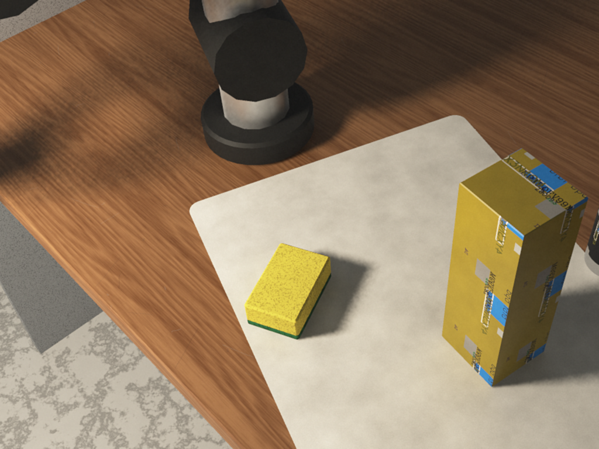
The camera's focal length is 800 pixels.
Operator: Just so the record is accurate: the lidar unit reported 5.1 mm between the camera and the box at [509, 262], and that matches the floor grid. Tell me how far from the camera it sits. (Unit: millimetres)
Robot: About 610 mm, going by the photo. Is 5.1 mm a typo?
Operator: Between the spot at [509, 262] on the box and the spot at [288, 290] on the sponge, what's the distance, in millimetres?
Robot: It comes to 247 mm.
